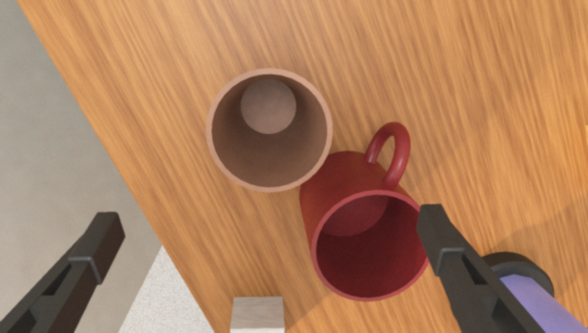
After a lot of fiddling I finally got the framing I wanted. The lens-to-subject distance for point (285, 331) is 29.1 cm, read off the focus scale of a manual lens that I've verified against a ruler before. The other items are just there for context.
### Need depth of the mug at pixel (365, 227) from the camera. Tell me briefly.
The camera is 26.7 cm from the mug at pixel (365, 227).

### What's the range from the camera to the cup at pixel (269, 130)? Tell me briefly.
The depth is 24.3 cm.

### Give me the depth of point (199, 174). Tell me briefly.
25.2 cm.

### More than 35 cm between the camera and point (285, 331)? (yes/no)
No.

